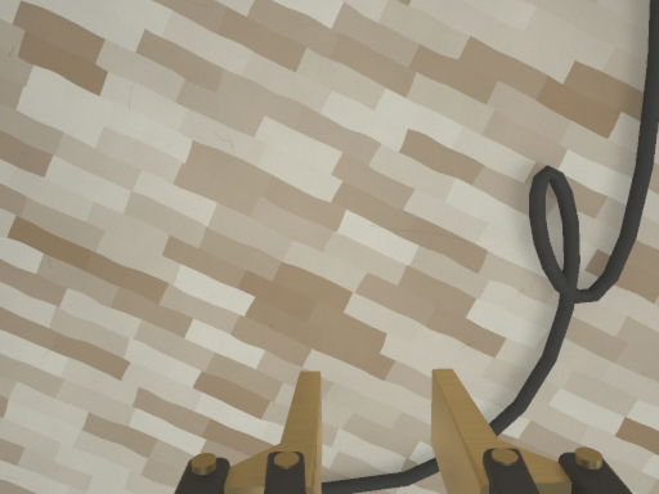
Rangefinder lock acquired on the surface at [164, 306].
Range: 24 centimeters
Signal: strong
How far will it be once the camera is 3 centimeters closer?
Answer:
That would be 21 centimeters.
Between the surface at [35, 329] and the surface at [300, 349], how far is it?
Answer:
I get 12 centimeters.
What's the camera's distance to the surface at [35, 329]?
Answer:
That's 24 centimeters.
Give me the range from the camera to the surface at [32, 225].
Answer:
It's 23 centimeters away.
